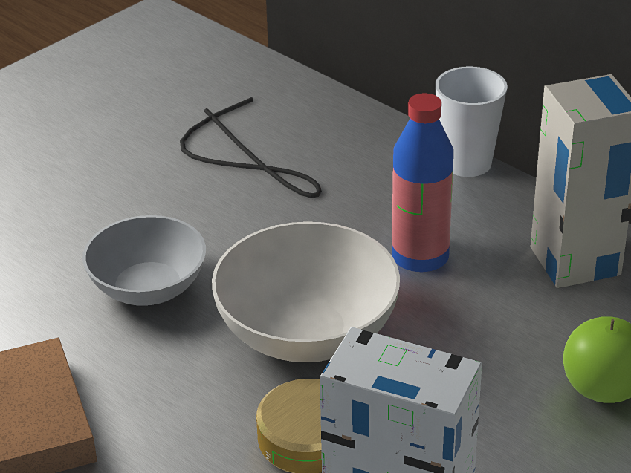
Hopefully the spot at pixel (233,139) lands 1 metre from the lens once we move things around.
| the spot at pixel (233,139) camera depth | 1.6 metres |
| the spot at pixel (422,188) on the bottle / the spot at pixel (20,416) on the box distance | 0.4 metres |
